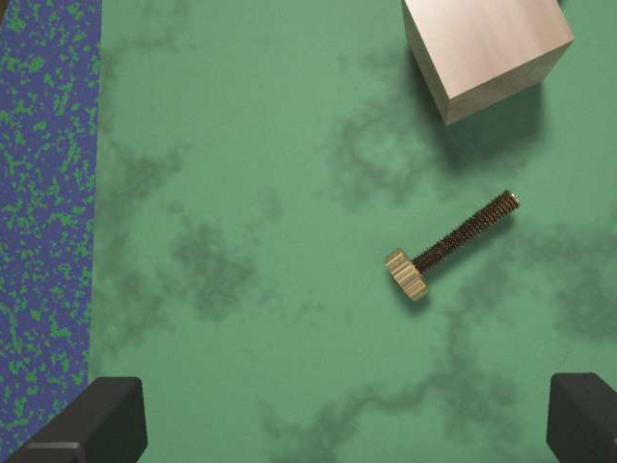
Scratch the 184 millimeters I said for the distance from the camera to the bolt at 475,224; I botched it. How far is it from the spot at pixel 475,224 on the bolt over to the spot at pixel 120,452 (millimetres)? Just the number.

122

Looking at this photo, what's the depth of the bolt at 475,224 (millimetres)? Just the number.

152

